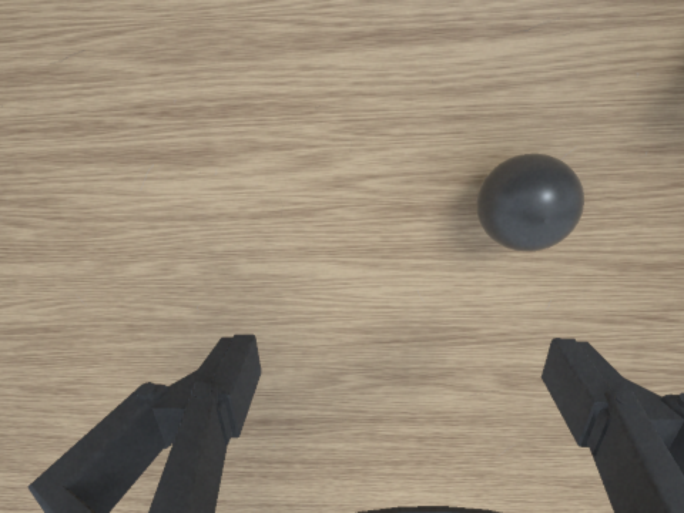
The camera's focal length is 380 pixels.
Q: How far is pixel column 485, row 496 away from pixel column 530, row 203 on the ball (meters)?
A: 0.256m
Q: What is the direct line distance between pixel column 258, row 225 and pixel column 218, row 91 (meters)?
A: 0.067m
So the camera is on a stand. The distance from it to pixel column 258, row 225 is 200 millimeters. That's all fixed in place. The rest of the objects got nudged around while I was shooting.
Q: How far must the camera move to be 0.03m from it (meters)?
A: 0.17m
